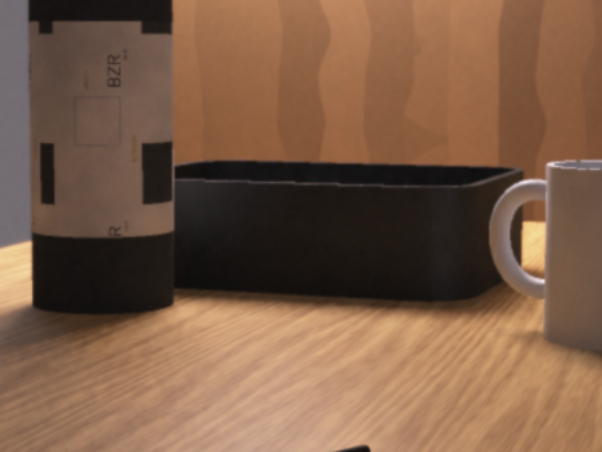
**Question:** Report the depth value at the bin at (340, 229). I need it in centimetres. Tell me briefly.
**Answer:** Somewhere near 93 centimeters.

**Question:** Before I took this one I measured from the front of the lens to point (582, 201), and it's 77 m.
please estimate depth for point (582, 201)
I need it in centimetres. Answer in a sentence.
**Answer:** That 77 m doesn't fit this picture. I'd estimate 77.1 centimeters.

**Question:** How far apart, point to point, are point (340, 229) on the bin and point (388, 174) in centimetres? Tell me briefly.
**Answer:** Estimated: 17.9 centimeters.

